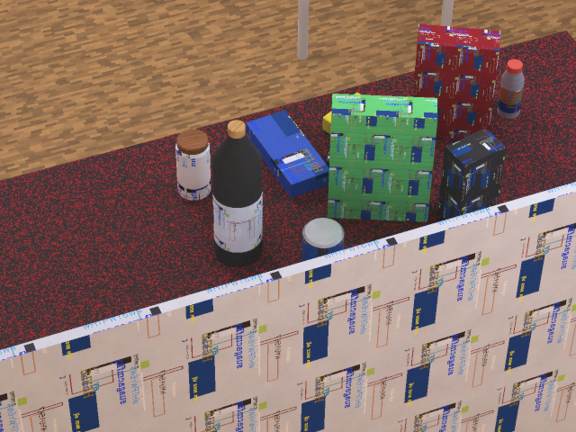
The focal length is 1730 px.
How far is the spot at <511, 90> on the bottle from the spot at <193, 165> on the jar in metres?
0.66

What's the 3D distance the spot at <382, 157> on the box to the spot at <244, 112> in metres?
1.47

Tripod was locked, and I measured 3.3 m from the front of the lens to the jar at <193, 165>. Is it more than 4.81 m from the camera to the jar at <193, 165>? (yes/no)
no

